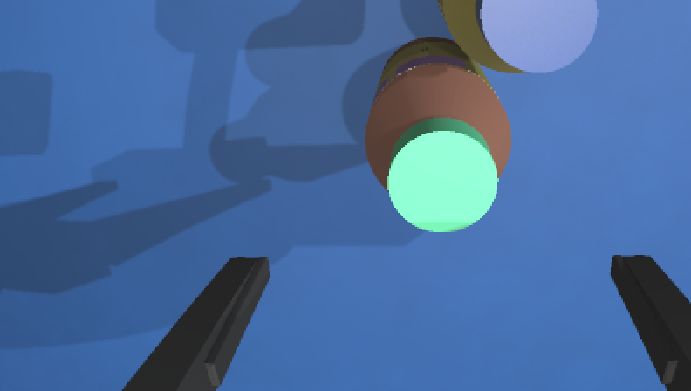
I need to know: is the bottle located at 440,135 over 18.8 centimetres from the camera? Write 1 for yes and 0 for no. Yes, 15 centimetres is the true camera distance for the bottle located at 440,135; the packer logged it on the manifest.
0
